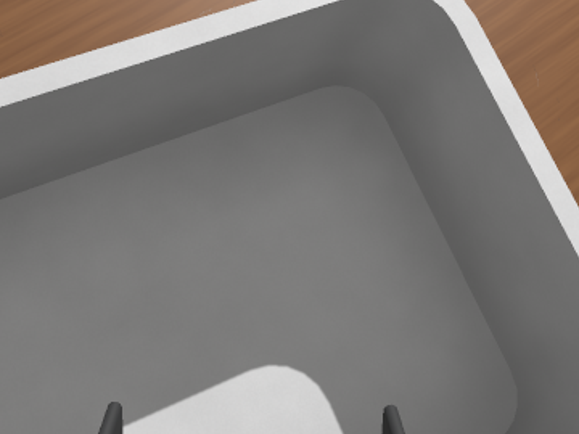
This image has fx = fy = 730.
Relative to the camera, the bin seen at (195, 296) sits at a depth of 253 mm.
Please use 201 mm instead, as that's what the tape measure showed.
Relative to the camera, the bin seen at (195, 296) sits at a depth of 201 mm.
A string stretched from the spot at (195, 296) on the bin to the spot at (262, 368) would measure 27 mm.
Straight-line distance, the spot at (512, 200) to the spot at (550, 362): 45 mm.
